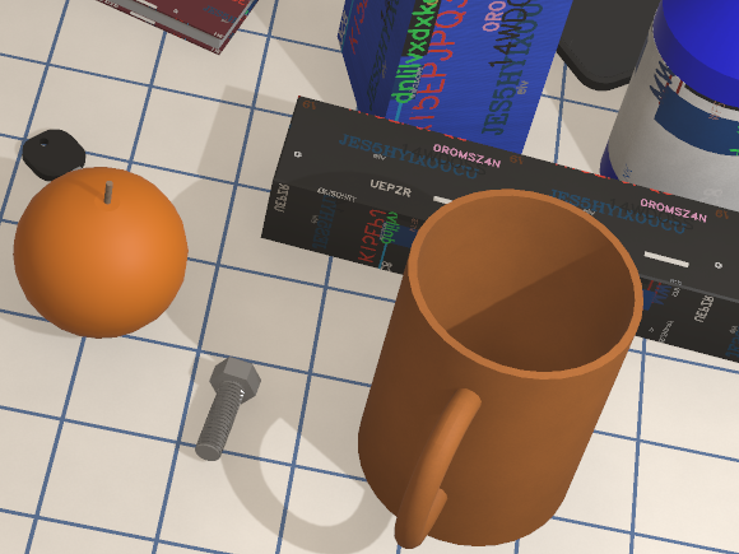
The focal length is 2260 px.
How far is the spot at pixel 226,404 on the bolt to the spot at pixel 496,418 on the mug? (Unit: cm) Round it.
12 cm
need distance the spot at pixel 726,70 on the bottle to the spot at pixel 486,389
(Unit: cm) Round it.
18 cm
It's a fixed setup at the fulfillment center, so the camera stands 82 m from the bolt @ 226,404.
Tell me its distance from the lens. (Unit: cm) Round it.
82 m can't be right. It looks like about 82 cm.
